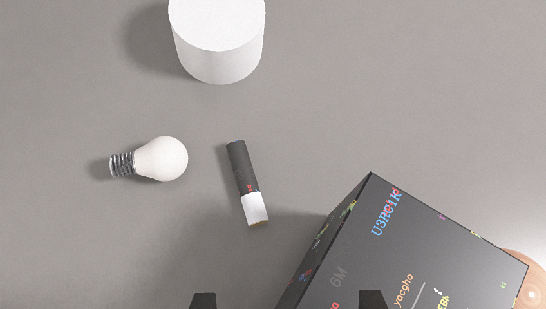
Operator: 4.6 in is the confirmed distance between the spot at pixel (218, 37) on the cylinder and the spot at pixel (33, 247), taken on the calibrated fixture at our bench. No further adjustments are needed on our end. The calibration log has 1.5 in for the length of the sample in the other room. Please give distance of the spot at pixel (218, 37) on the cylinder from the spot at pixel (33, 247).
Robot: 4.6 in
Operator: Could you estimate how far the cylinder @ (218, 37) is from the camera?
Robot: Approximately 7.5 in
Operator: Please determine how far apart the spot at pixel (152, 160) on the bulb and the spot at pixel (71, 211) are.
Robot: Approximately 1.7 in
